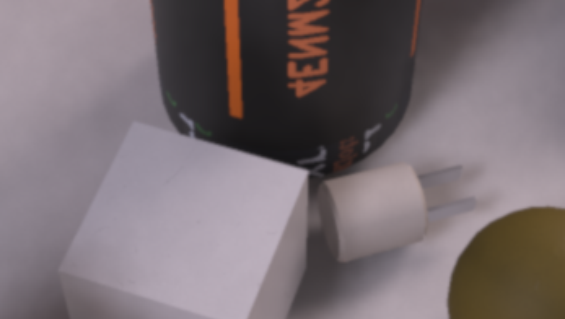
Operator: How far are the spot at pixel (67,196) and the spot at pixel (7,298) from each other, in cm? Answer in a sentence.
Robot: The straight-line distance between the spot at pixel (67,196) and the spot at pixel (7,298) is 4.2 cm.
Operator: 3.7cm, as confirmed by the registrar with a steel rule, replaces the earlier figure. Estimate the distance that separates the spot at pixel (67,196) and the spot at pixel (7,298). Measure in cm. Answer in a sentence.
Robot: Measured in 3D, the distance from the spot at pixel (67,196) to the spot at pixel (7,298) is 3.7 cm.
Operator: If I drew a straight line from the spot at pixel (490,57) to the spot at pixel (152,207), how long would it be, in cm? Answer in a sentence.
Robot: In the real scene, the spot at pixel (490,57) and the spot at pixel (152,207) are separated by 13.9 cm, point to point.
